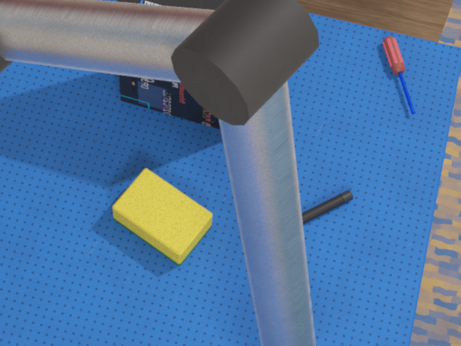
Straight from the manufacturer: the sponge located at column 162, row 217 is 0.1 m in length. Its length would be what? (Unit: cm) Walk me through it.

Physical span = 10.0 cm, as given
So the length is 10.0 cm.
